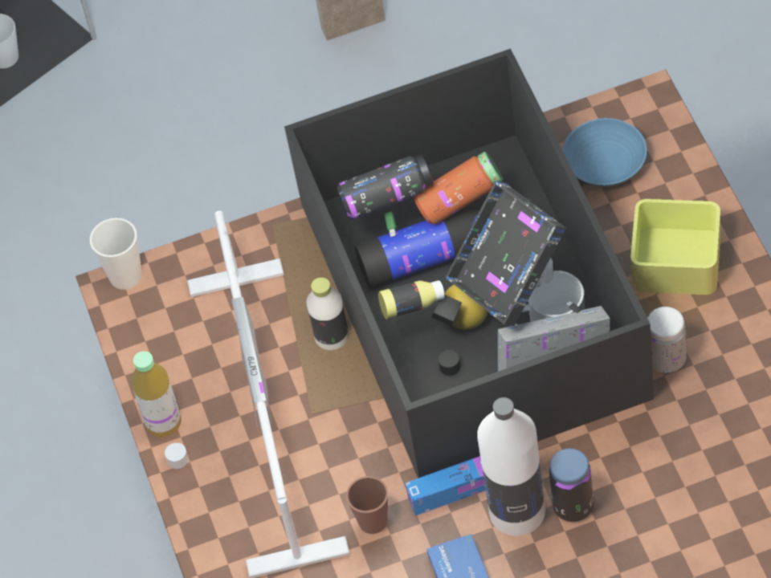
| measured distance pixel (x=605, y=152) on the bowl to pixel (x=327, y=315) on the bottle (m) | 0.6 |
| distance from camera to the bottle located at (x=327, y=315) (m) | 4.39 |
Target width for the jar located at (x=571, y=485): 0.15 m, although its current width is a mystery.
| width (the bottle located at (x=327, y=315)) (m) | 0.05 |
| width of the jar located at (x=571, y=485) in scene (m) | 0.06 |
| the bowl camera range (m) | 4.64 |
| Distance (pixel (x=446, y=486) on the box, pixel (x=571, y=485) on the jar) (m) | 0.21 |
